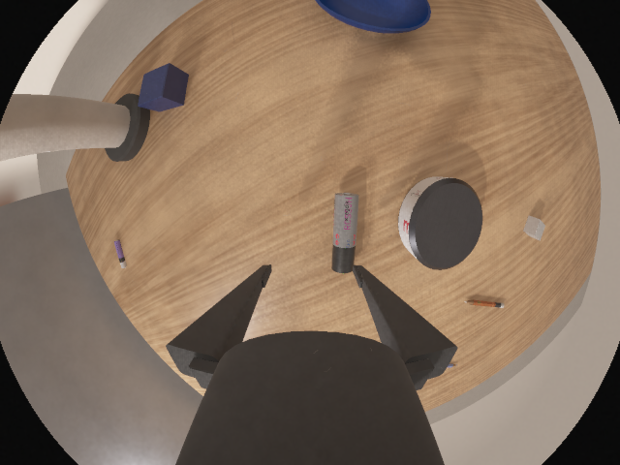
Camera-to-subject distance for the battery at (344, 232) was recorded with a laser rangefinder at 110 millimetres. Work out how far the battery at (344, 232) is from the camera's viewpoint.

110 millimetres

